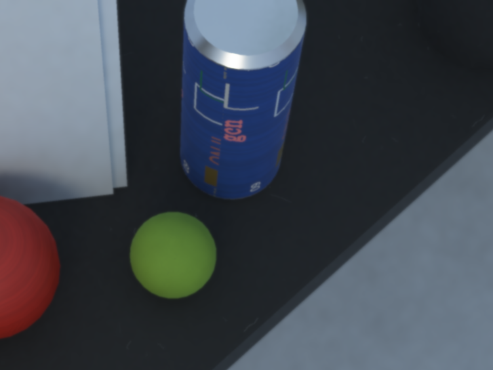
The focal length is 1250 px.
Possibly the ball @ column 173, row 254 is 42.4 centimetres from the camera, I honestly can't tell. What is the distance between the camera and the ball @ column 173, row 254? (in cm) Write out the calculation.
Physical size ≈ 4.2 cm
Edge pixels: (130, 255), (216, 255)
Apparent size = 216 − 130 = 86 px
Distance from the camera = focal length × physical size ÷ apparent size = 1250 × 4.2 ÷ 86 = 61.0 cm
